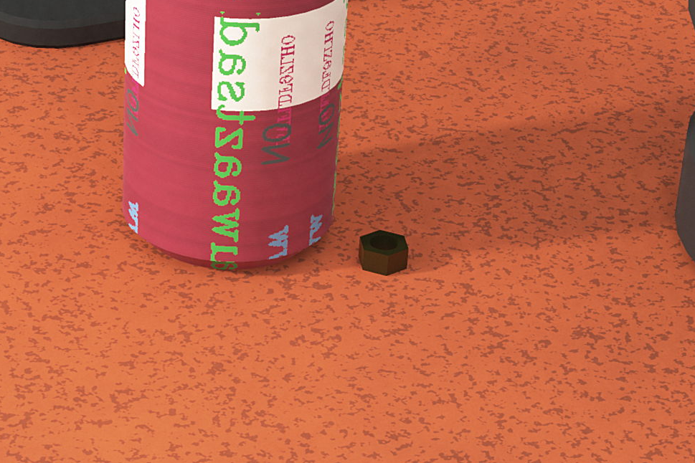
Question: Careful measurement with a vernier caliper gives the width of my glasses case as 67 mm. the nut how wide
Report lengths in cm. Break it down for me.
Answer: Distance from the camera ~ 68.8 cm
Edges: (358, 251), (407, 254)
Size in pixels = sqrt((407 - 358)**2 + (254 - 251)**2) = 49 px
Focal length ~ 2450 px
True size = distance from the camera * size in pixels / focal length = 68.8 * 49 / 2450 = 1.4 cm
